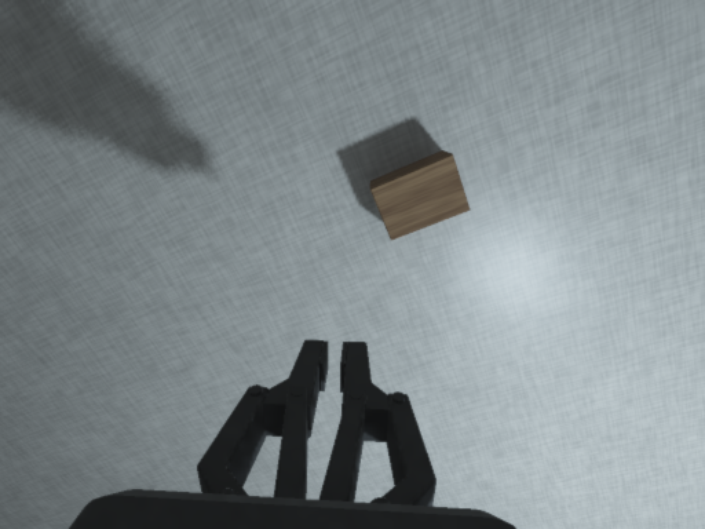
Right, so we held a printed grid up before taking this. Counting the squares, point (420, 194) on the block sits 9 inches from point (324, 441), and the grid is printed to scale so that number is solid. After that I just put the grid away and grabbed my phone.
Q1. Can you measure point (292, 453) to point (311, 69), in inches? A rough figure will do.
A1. 8 inches.

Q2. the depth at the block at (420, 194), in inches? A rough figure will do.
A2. 7 inches.

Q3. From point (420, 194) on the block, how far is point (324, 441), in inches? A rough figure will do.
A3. 9 inches.

